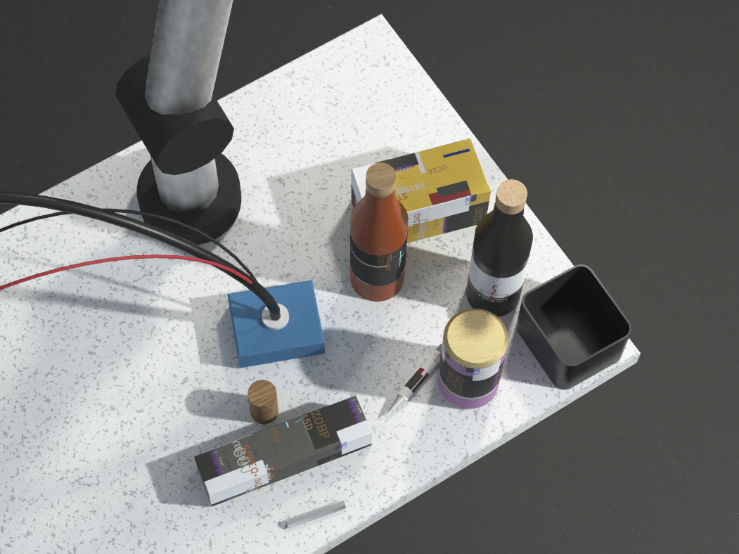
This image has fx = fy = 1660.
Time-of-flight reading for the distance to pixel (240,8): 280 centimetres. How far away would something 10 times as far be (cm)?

2800 cm

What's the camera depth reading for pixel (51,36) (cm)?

277 cm

